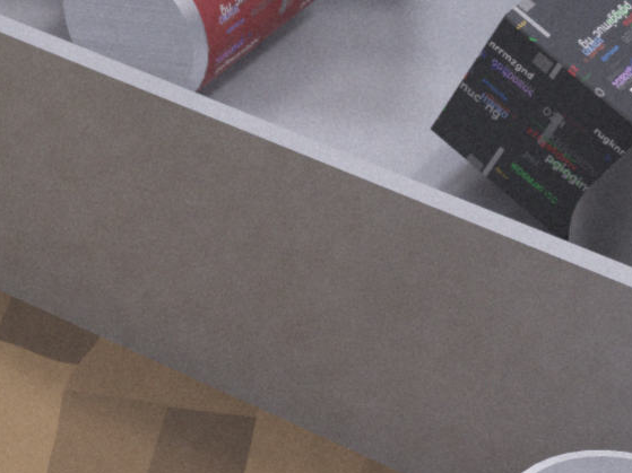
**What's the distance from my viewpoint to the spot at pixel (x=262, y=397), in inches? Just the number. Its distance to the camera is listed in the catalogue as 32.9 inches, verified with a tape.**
32.9

